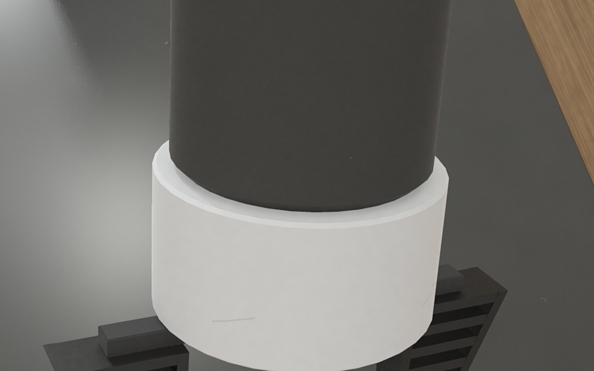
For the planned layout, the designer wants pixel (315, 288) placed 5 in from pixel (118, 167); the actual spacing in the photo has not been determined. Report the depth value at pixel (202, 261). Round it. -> 11 in
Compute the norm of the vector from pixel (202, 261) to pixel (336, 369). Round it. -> 2 in
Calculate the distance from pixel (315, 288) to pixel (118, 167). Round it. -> 13 in
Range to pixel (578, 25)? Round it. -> 45 in
